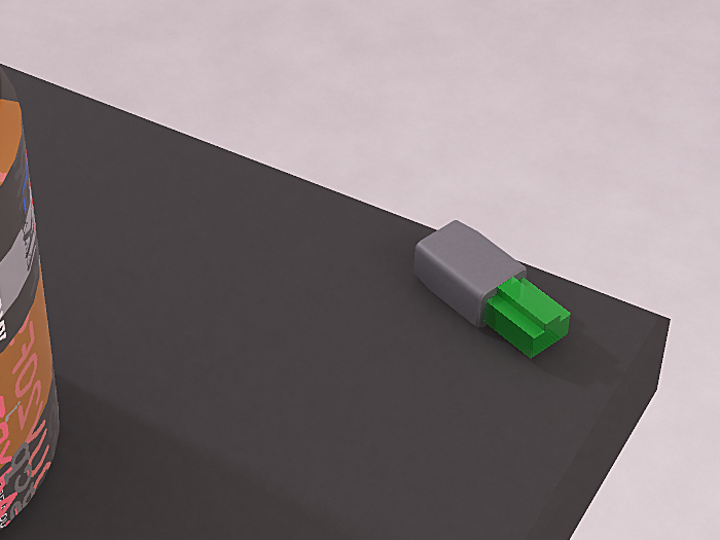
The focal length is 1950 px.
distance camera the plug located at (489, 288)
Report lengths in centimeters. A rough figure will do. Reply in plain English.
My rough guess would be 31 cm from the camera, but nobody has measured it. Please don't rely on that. Looks like 43 cm.
